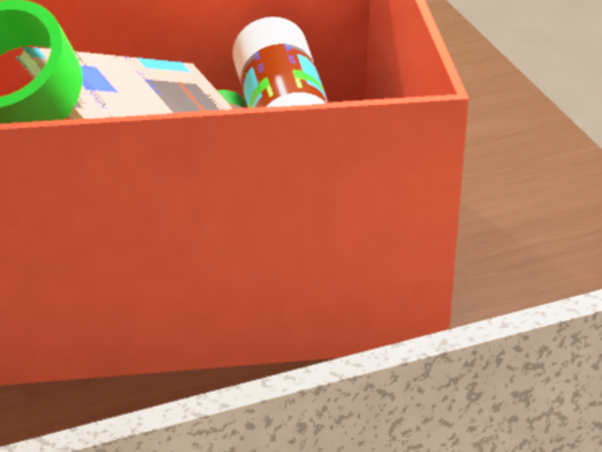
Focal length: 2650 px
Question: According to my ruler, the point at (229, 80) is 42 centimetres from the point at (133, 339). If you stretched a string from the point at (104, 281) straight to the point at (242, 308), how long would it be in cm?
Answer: 14 centimetres

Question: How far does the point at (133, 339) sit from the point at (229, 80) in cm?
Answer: 42 centimetres

